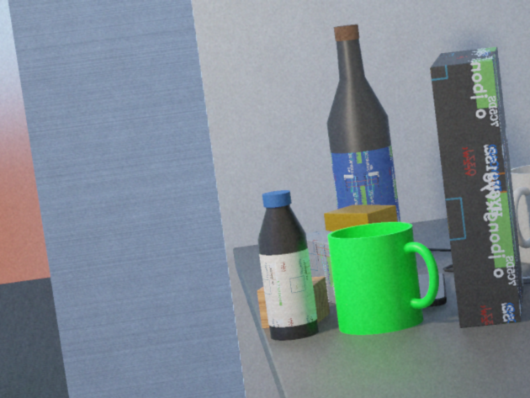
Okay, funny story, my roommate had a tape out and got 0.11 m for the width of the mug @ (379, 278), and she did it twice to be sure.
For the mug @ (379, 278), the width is 0.11 m.
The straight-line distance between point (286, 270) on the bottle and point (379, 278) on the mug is 0.1 m.
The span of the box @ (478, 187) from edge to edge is 0.07 m.
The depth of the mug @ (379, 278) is 1.91 m.
